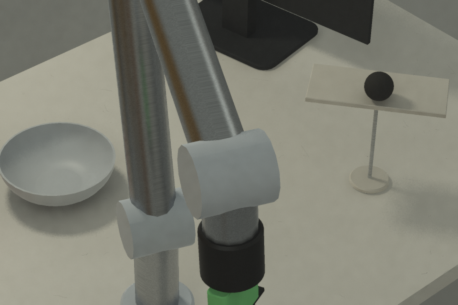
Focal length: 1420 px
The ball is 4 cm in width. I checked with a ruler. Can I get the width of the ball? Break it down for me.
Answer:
Physical size ≈ 4.0 cm, as given
No estimate is needed, so the answer is 4.0 cm.
